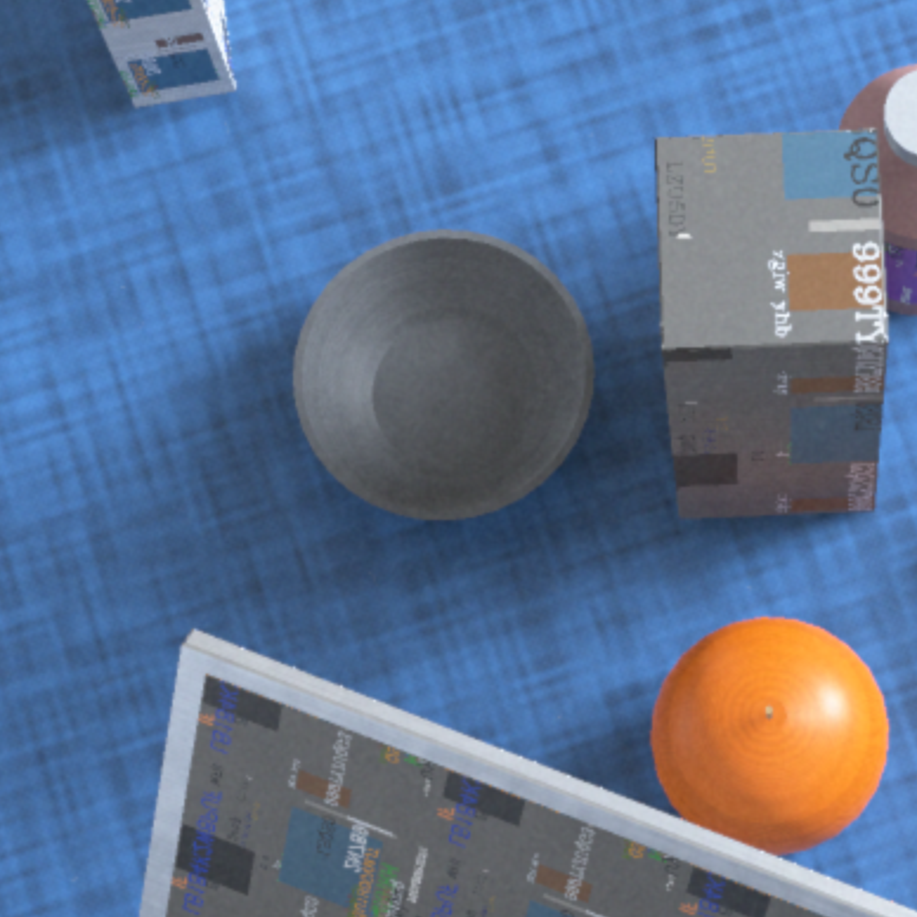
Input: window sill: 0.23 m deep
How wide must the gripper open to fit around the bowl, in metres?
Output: 0.1 m.
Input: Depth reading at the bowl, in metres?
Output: 1.55 m.
